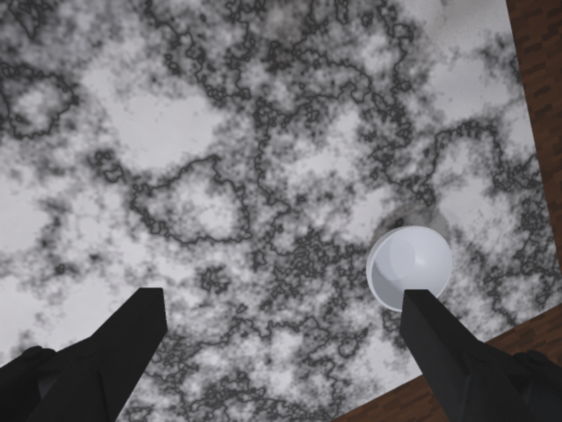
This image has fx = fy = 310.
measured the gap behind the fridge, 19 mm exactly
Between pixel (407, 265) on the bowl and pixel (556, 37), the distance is 1449 mm.
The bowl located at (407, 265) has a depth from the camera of 405 mm.
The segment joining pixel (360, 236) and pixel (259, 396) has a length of 249 mm.
